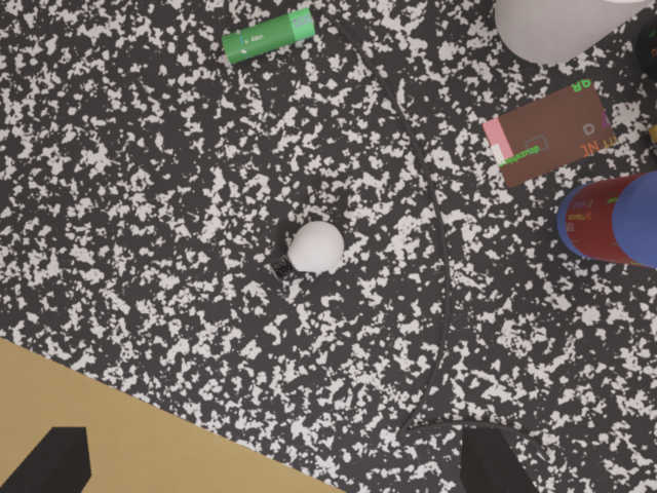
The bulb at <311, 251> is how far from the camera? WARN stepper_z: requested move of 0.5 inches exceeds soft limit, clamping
14.6 inches
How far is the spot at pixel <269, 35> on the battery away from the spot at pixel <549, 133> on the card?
8.9 inches
